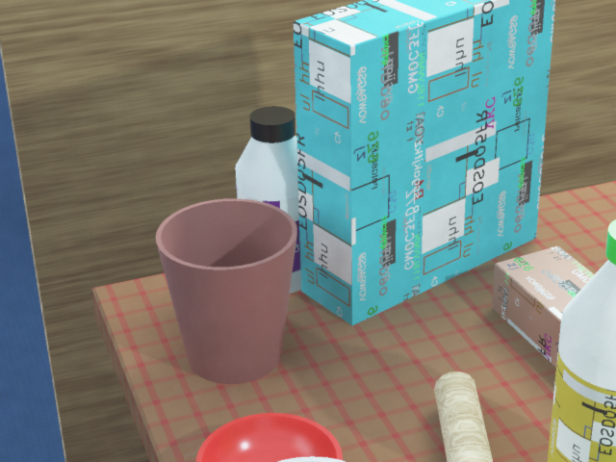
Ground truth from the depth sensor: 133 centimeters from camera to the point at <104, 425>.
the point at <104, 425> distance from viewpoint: 133 centimeters.
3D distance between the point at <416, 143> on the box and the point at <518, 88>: 9 centimeters.
